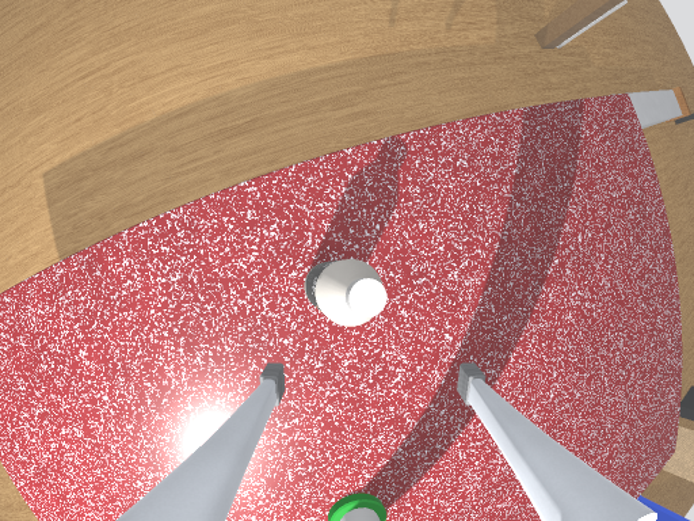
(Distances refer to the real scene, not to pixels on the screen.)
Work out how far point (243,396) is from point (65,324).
About 272 mm apart.
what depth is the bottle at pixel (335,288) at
About 291 mm from the camera.
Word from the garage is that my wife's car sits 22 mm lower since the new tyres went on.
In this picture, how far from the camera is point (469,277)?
Depth: 489 mm.
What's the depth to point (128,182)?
The camera is 943 mm from point (128,182).
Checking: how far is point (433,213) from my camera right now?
That's 479 mm.
